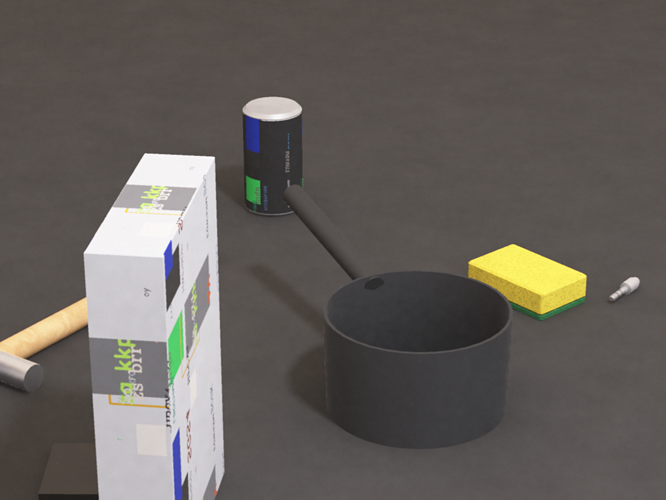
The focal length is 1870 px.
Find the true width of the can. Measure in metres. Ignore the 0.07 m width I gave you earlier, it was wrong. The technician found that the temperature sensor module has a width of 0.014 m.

0.06

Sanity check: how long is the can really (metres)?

0.13

